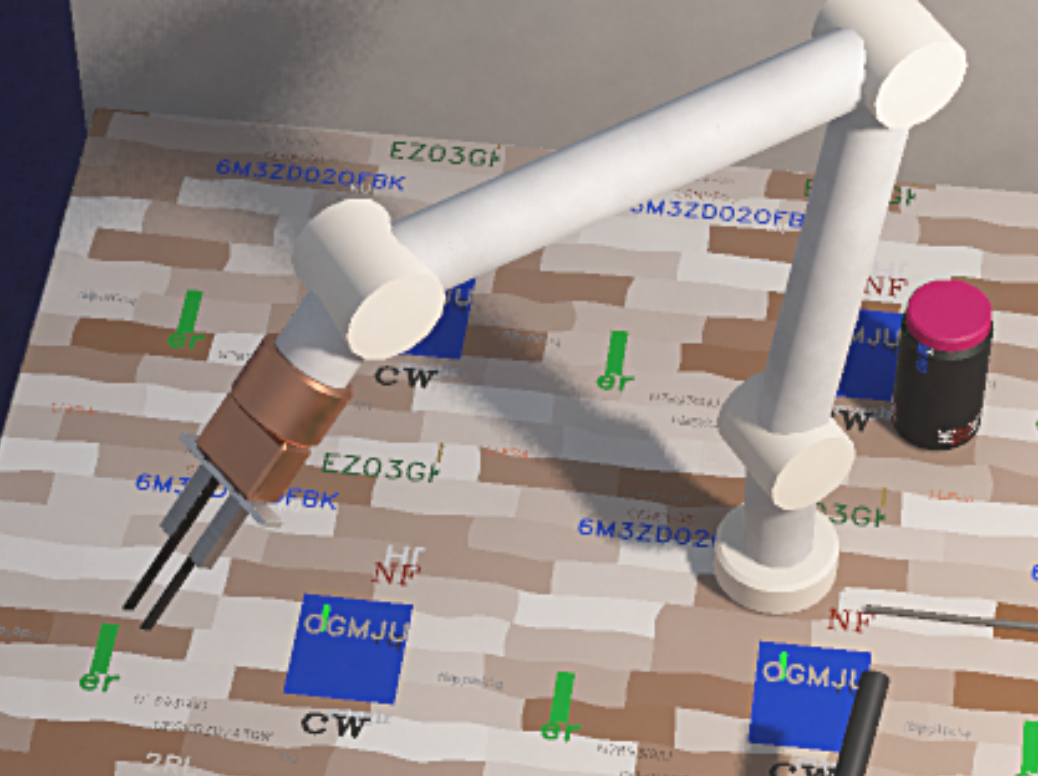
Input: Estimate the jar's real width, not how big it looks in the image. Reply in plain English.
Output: It's about 0.07 m across.
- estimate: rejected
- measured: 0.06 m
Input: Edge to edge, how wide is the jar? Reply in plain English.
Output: That's given as 0.06 m.
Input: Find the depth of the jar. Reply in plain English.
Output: That's 2.46 m.
